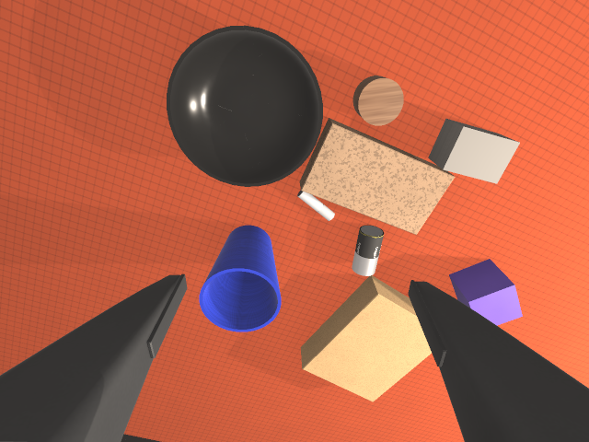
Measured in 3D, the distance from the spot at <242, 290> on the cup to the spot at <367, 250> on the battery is 13.7 cm.
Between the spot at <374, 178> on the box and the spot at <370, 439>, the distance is 46.1 cm.
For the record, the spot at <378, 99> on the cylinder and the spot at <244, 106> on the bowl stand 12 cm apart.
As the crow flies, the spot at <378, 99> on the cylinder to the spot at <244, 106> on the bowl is 12 cm.
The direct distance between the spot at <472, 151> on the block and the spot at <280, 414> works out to 45.8 cm.
